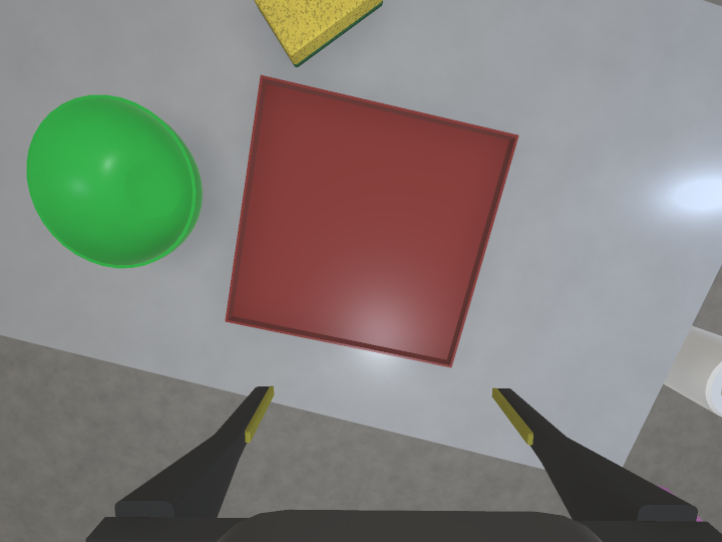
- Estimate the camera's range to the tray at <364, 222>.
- Roughly 35 centimeters
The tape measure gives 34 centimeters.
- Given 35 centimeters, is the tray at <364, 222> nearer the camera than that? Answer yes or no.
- Yes
